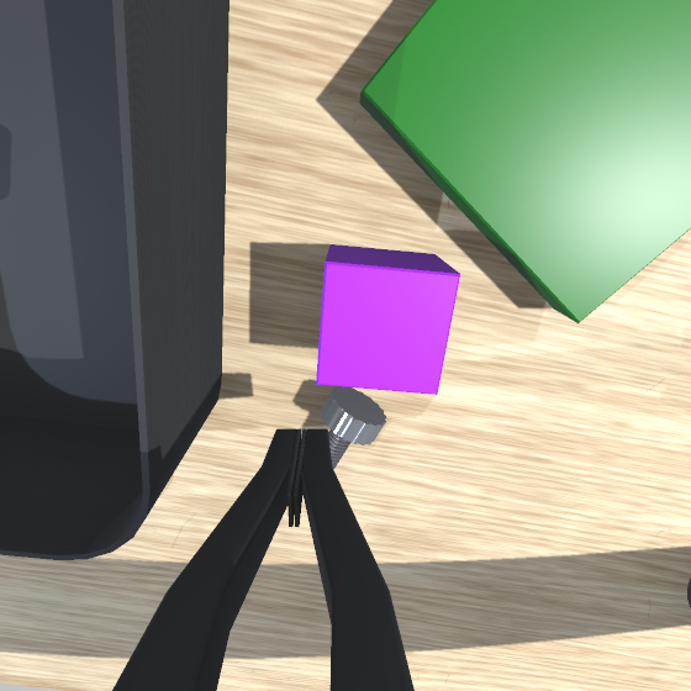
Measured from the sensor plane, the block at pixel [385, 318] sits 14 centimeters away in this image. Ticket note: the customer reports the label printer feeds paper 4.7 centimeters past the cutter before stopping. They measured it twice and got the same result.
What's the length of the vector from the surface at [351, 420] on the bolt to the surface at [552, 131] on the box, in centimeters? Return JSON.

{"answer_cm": 12.8}

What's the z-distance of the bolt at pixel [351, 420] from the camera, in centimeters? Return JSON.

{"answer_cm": 17.5}

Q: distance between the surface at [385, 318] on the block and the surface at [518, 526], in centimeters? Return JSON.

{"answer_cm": 16.3}

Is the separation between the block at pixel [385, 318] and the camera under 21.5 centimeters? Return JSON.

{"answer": true}

